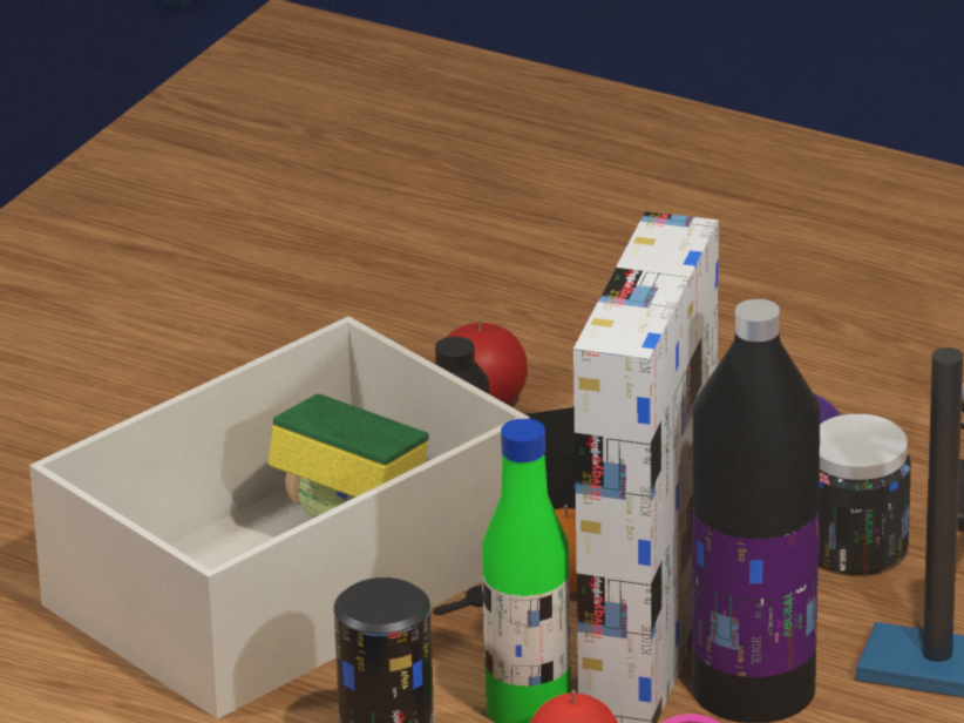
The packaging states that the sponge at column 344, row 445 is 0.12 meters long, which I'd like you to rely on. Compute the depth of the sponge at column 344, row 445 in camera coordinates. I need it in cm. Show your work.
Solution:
Actual span = 12.0 cm, as given
Edge pixels: (273, 422), (409, 471)
Span in the image = sqrt((409 - 273)^2 + (471 - 422)^2) = 145 px
Focal length: about 4890 px
Distance from the camera = focal length * actual span / span in the image = 4890 * 12.0 / 145 = 404.7 cm
